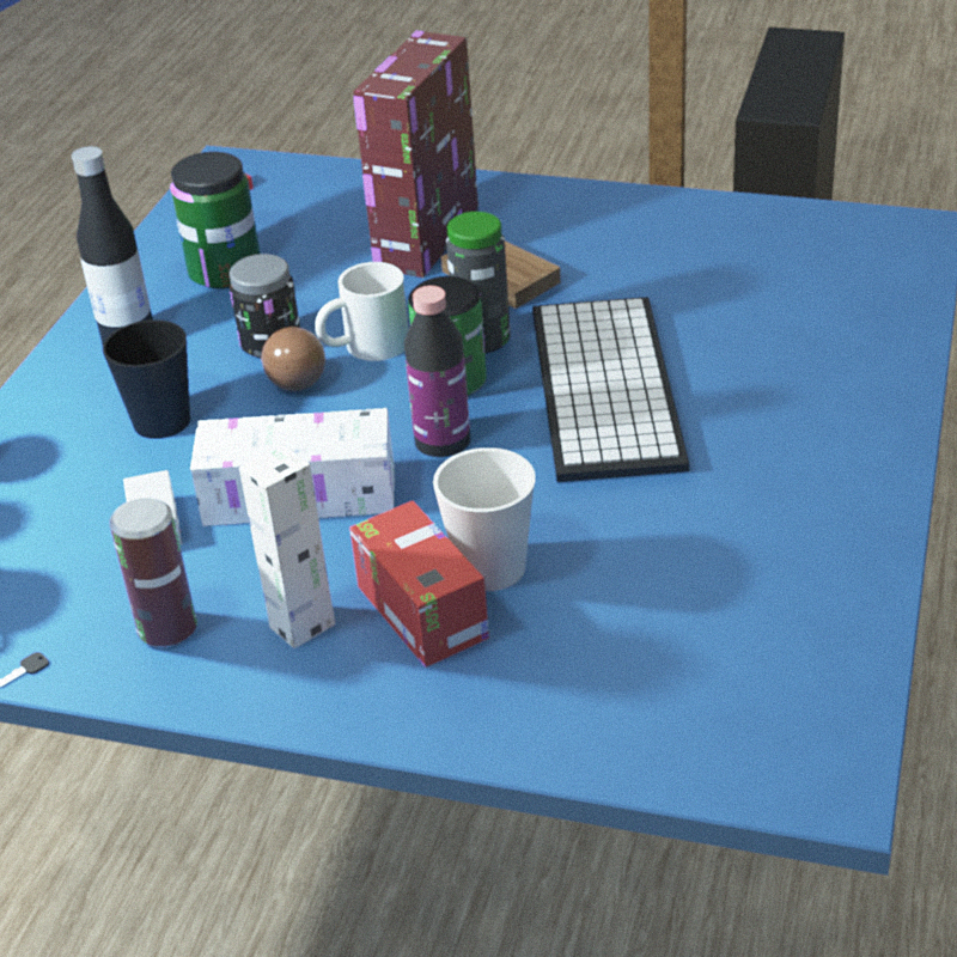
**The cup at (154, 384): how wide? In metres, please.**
0.07 metres

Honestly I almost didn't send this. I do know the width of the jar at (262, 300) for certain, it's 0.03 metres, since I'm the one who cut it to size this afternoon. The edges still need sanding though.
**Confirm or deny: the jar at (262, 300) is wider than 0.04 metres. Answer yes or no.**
no

